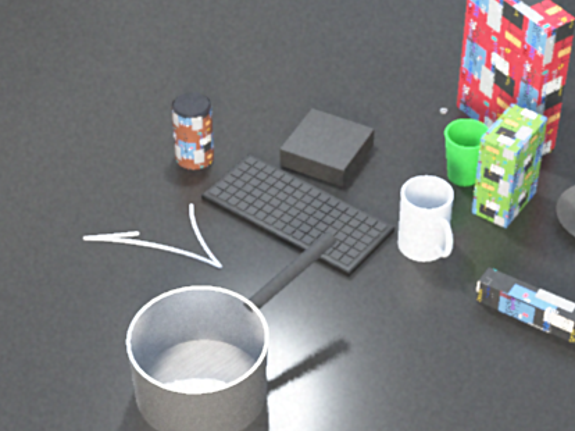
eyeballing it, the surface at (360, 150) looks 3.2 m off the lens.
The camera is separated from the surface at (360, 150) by 2.5 m.
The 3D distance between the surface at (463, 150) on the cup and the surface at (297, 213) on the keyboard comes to 0.3 m.
